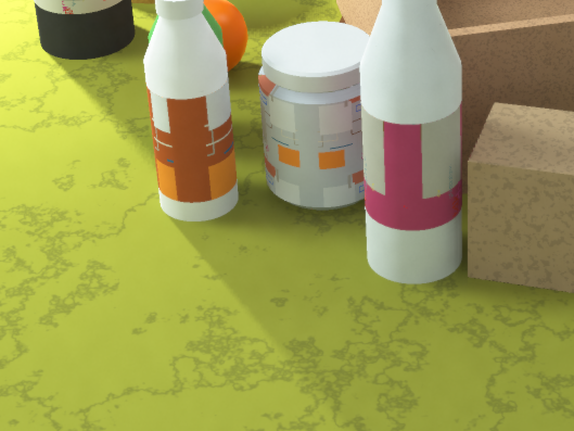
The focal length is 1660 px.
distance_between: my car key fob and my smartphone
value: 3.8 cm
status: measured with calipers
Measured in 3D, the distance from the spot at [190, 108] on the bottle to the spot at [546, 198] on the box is 23.3 cm.
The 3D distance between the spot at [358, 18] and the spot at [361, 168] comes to 20.4 cm.
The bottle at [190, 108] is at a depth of 105.3 cm.
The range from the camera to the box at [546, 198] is 98.1 cm.
